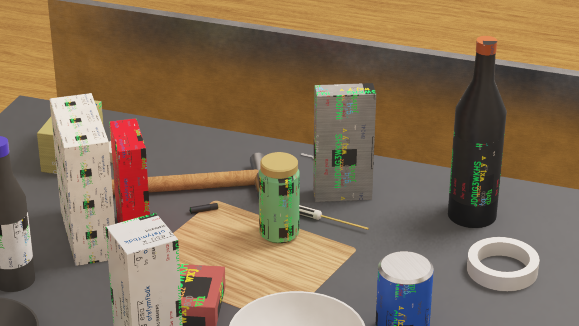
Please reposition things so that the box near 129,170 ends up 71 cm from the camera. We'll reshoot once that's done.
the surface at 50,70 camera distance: 403 cm.
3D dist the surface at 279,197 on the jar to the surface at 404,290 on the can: 29 cm.
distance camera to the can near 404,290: 176 cm.
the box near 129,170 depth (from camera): 194 cm.
